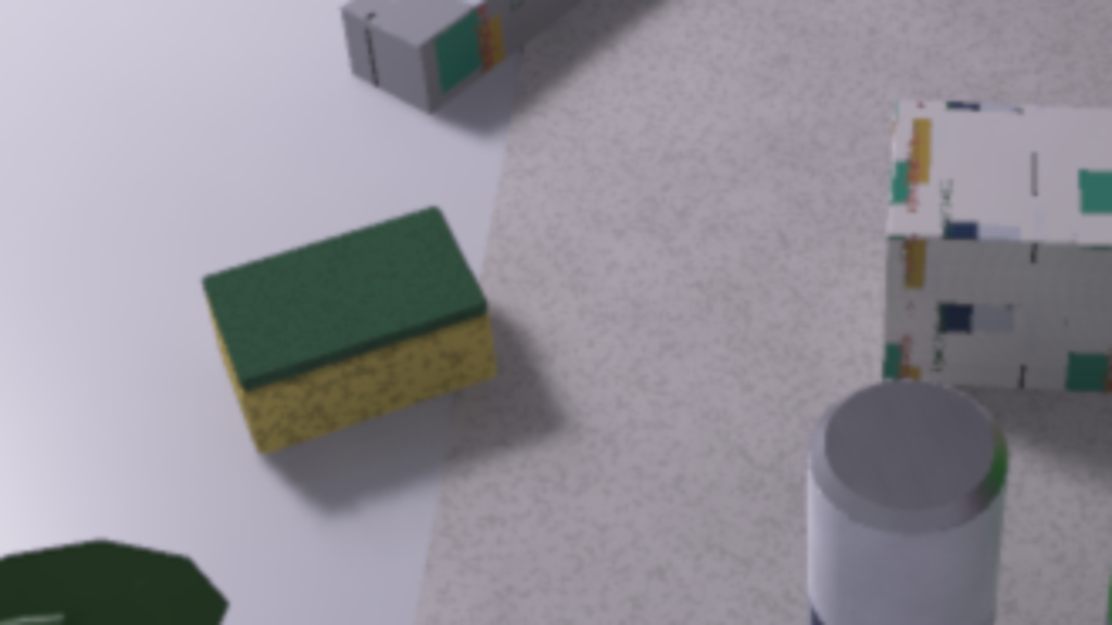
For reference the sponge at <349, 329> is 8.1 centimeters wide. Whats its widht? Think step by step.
Physical span = 8.1 cm (your figure)
So the width is 8.1 cm.
